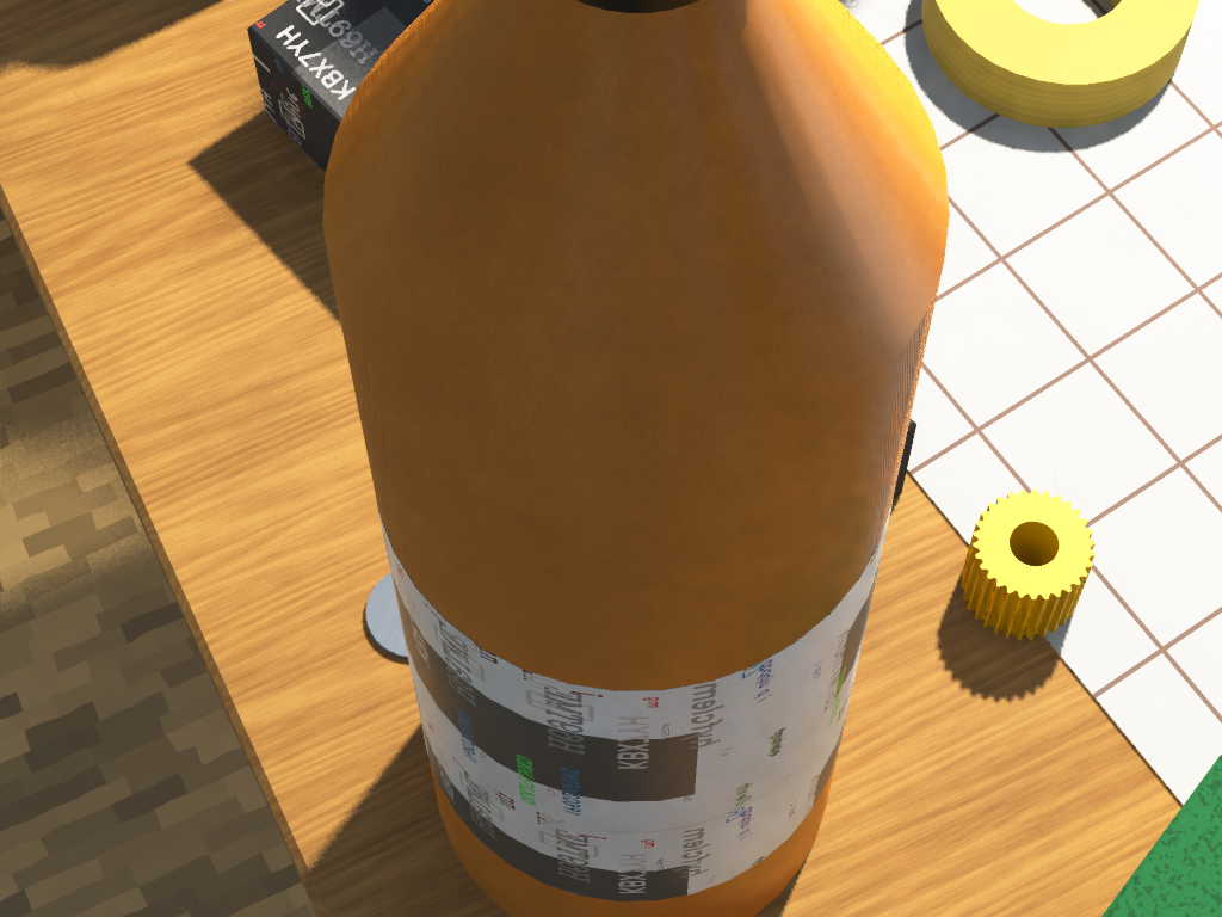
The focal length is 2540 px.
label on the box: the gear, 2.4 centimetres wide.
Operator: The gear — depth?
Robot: 53.5 centimetres from the camera.
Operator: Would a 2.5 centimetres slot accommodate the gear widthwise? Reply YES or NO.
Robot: YES
